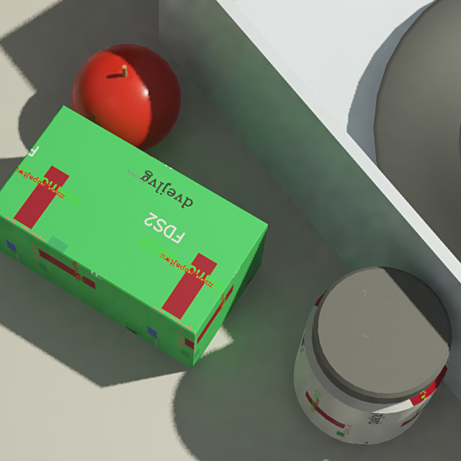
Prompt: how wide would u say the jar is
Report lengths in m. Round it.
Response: About 0.07 metres

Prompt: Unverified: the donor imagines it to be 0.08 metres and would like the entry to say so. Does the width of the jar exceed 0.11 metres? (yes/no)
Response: No

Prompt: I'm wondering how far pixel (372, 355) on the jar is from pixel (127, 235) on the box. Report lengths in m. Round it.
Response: About 0.15 metres

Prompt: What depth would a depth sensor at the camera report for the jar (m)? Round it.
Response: About 0.72 metres

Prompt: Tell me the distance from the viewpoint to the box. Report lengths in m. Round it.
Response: About 0.77 metres

